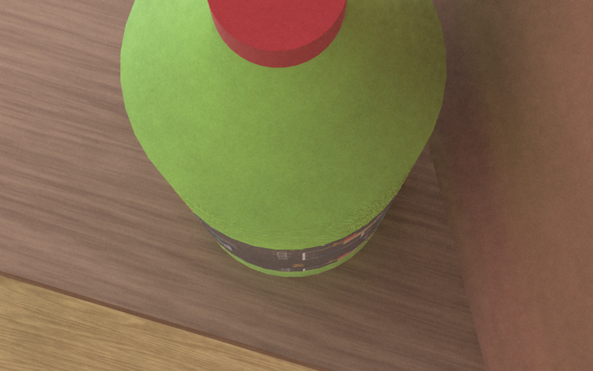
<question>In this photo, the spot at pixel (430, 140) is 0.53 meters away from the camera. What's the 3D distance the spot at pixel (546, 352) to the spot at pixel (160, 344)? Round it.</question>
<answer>Approx. 0.81 meters.</answer>
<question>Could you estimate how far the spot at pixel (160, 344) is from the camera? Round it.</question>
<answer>Approx. 1.17 meters.</answer>
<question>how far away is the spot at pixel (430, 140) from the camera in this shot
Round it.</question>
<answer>0.53 meters.</answer>
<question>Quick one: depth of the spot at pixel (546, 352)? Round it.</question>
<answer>Approx. 0.38 meters.</answer>
